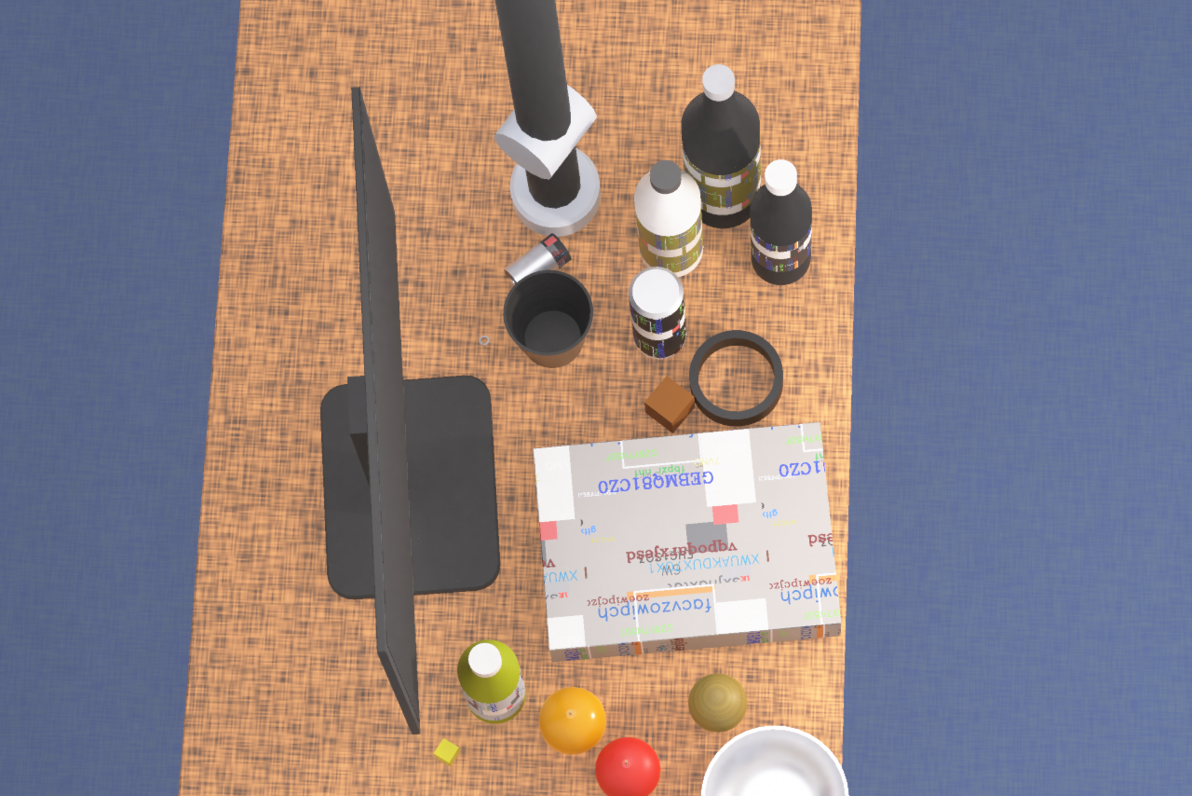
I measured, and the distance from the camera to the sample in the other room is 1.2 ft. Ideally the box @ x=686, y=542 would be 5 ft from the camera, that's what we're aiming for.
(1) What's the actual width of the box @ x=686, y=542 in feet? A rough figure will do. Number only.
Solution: 1
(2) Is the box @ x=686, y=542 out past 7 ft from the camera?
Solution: yes
